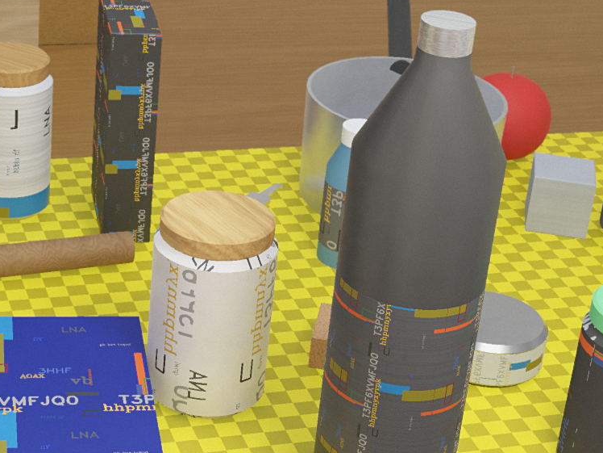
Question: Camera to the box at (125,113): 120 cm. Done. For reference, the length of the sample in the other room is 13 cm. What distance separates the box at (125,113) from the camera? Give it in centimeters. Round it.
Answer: 120 cm

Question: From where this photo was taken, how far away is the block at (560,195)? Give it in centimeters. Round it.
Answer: 132 cm

